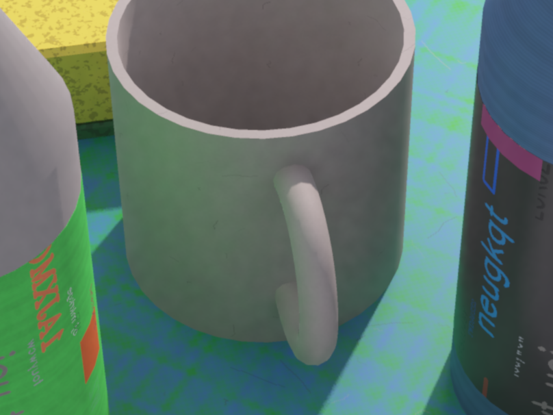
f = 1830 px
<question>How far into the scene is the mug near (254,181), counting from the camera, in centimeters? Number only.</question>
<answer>46.7</answer>
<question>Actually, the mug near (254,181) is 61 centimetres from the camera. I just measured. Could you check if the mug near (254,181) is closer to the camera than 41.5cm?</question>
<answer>Nope.</answer>
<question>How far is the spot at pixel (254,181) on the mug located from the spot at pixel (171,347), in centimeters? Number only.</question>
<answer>8.8</answer>
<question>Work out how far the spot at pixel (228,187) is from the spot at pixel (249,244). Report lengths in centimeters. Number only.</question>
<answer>2.8</answer>
